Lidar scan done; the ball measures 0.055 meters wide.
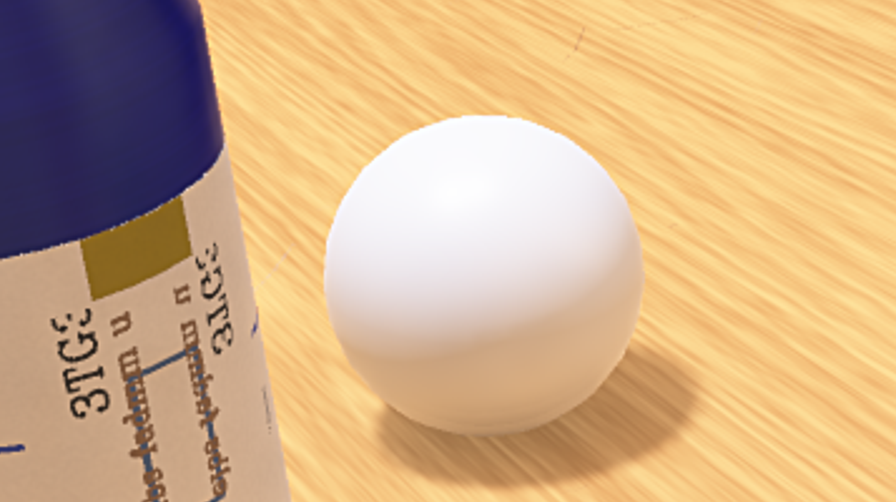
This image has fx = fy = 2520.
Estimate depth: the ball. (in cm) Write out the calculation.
Physical span ≈ 5.5 cm (your figure)
Opposite edges: (325, 276), (643, 276)
Span in the image = 643 - 325 = 318 px
Distance from the camera = focal length * physical span / span in the image = 2520 * 5.5 / 318 = 43.6 cm
